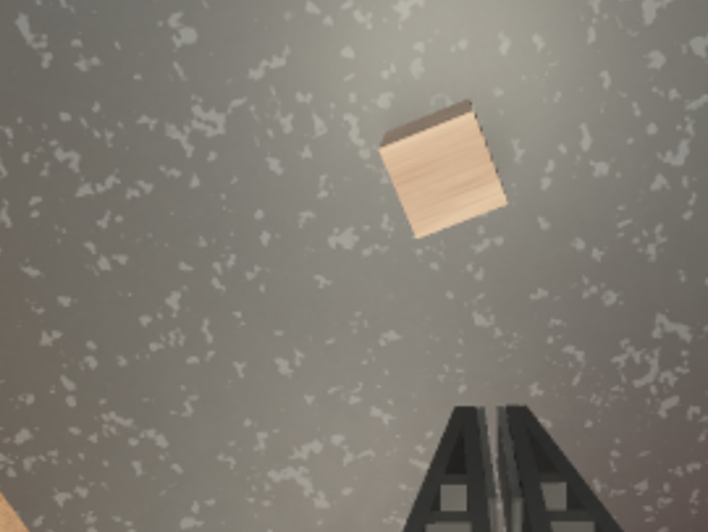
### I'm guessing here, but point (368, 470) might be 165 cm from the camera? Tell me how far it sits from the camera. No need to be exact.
Around 49 cm

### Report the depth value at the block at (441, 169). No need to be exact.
Around 37 cm

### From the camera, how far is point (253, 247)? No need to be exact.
Around 45 cm

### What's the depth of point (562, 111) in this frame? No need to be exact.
Around 40 cm

